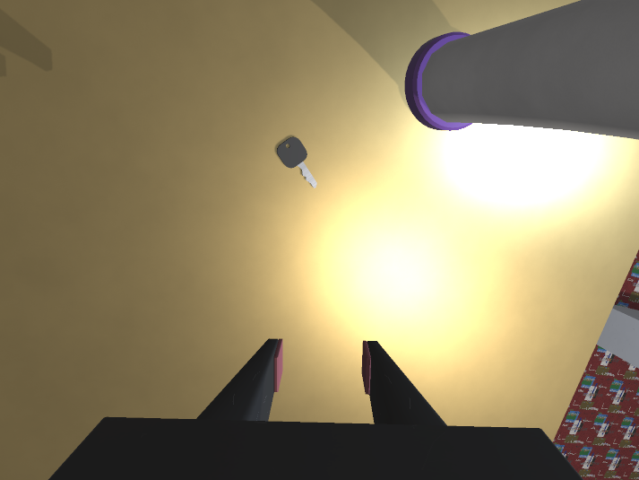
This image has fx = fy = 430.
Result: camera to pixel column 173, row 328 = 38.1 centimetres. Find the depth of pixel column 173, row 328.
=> It's 38.1 centimetres away.
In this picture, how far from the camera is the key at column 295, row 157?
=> 36.6 centimetres.
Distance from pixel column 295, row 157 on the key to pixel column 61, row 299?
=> Straight line: 22.5 centimetres.
